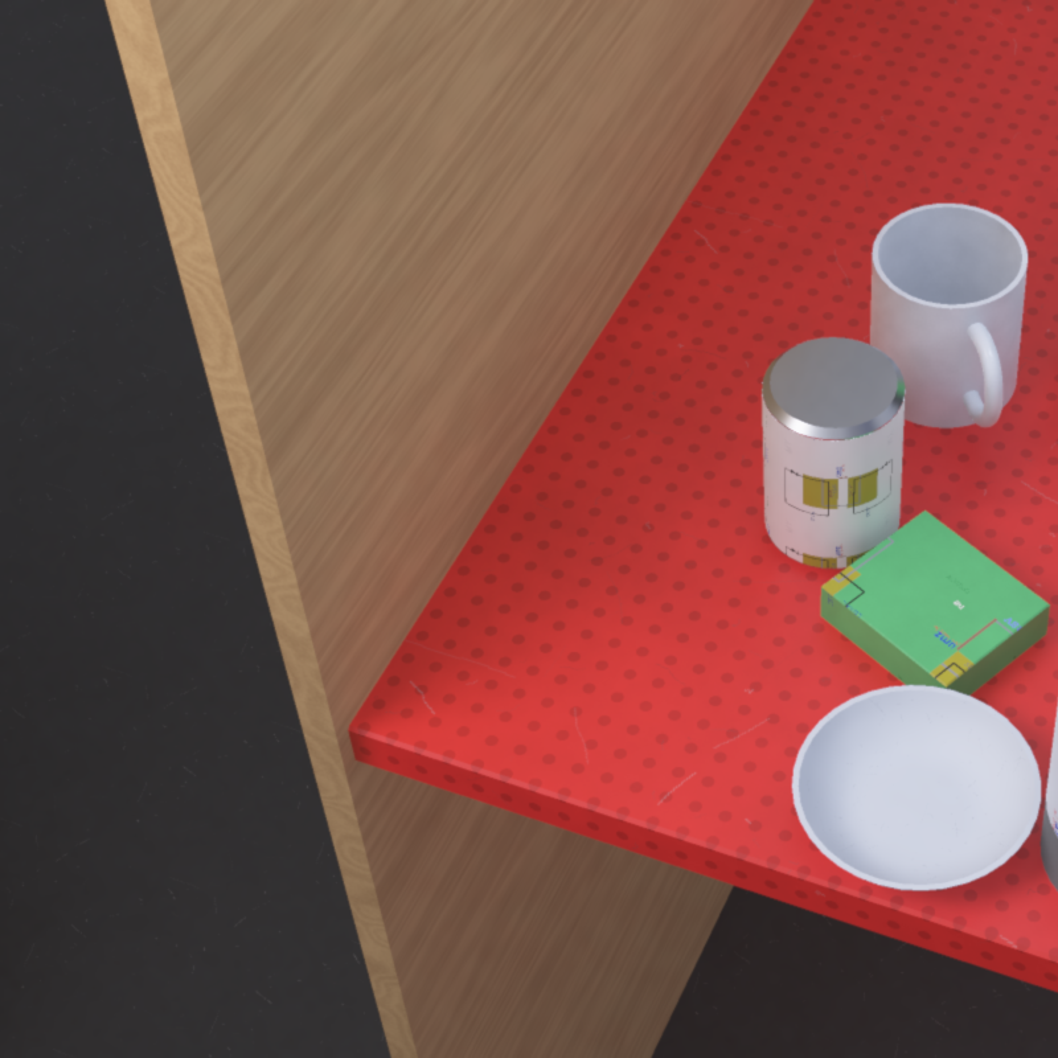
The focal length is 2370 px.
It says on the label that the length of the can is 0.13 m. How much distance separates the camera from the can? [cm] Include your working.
Actual span = 13.0 cm (as stated)
Endpoints: (833, 337), (833, 569)
Span in pixels = 569 − 337 = 232 px
Distance = focal length × actual span ÷ span in pixels = 2370 × 13.0 ÷ 232 = 132.8 cm
